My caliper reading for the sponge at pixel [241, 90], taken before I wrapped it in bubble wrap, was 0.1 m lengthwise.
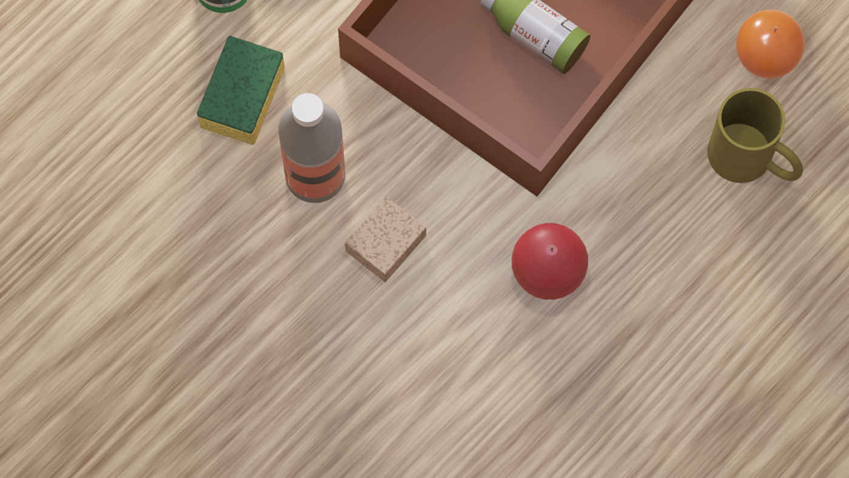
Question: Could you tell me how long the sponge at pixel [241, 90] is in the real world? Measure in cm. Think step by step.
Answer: Actual size ~ 10.0 cm (given)
Answer: 10.0 cm
